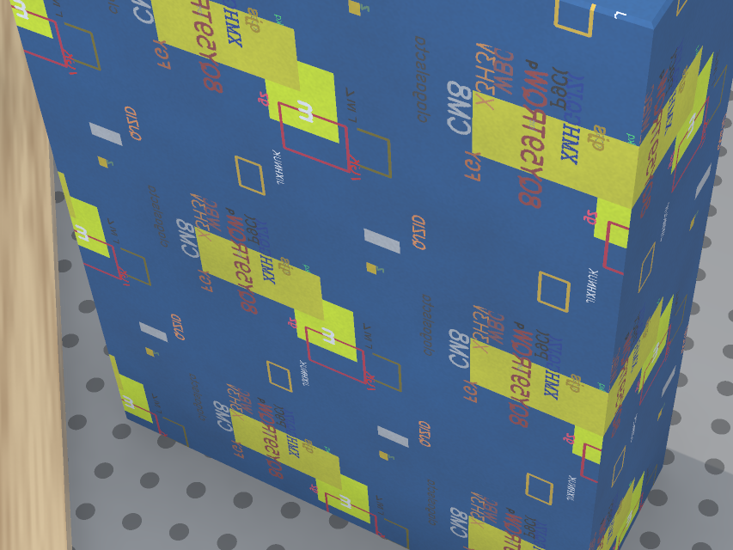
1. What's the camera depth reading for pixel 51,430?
Approximately 45.7 centimeters
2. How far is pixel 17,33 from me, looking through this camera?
Approximately 57.8 centimeters
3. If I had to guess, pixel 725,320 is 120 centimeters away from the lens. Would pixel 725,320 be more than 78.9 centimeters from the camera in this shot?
No
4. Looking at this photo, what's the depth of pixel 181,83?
Approximately 33.5 centimeters
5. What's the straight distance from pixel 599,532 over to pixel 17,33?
Approximately 31.1 centimeters
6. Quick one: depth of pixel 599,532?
Approximately 38.8 centimeters
